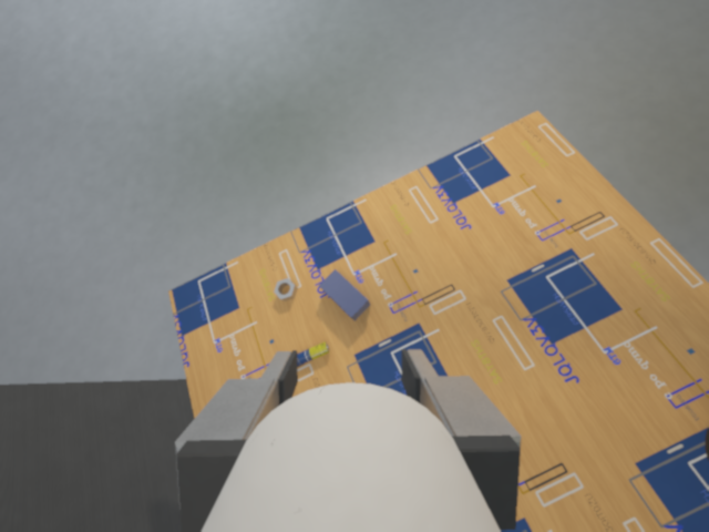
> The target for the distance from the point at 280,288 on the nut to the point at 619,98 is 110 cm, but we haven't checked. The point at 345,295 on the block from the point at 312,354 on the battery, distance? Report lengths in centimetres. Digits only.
8.1
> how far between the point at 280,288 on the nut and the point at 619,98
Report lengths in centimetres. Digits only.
171.1
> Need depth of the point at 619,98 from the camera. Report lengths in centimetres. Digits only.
129.2
